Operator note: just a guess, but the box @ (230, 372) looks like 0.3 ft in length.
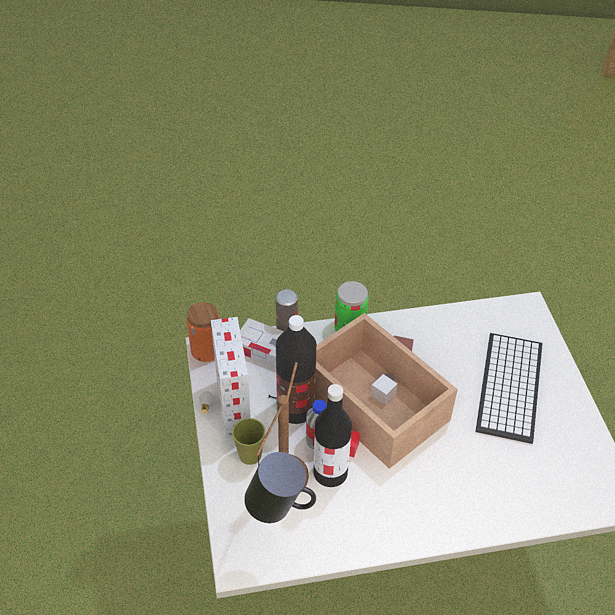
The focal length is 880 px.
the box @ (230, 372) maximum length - 0.7 ft
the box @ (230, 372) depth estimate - 6.1 ft
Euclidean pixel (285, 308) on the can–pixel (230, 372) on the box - 1 ft
